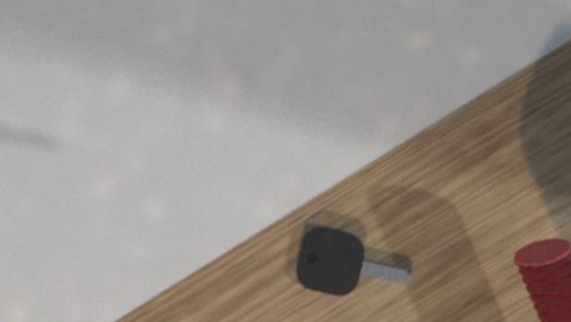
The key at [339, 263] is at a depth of 7 in.
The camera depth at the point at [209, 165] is 7 in.
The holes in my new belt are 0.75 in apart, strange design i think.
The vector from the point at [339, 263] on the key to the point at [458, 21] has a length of 4 in.
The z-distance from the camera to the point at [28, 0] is 7 in.
